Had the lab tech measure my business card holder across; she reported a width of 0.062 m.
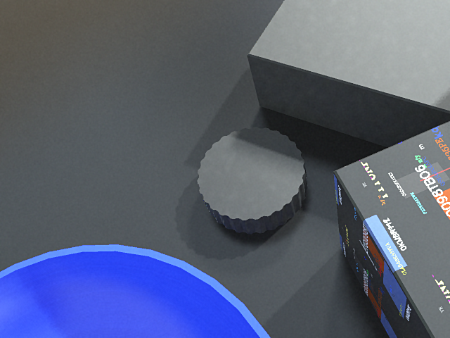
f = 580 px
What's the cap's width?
around 0.052 m
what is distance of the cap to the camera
around 0.285 m
